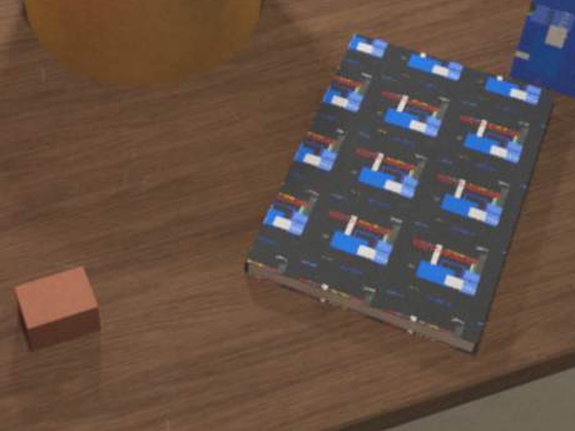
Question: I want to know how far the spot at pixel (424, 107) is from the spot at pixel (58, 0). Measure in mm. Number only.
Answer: 285

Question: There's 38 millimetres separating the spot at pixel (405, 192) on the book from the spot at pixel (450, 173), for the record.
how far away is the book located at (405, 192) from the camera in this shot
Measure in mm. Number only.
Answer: 837

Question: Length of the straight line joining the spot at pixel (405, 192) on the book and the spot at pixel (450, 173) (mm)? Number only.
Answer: 38

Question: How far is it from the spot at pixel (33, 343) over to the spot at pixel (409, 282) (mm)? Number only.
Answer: 248

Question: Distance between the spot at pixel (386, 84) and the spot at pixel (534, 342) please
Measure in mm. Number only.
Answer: 227

